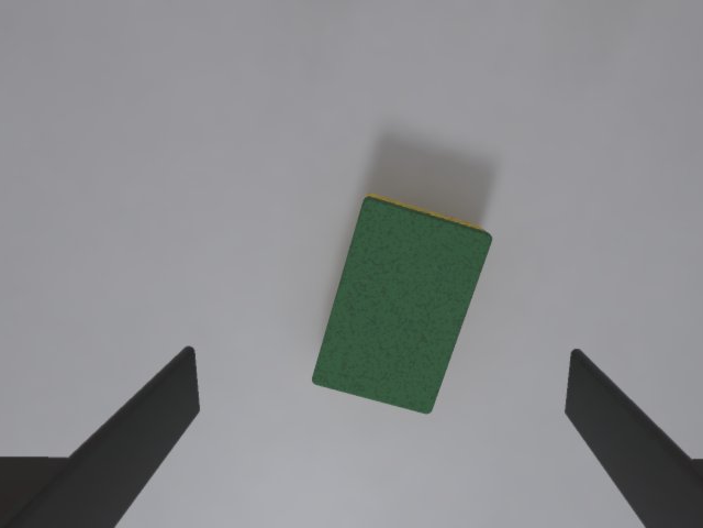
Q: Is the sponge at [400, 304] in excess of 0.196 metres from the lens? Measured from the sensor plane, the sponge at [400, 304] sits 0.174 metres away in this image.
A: No.
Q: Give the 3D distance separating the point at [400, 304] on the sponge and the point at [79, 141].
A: 0.14 metres.
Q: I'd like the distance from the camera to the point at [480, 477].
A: 0.214 metres.
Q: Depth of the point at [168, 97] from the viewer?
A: 0.186 metres.
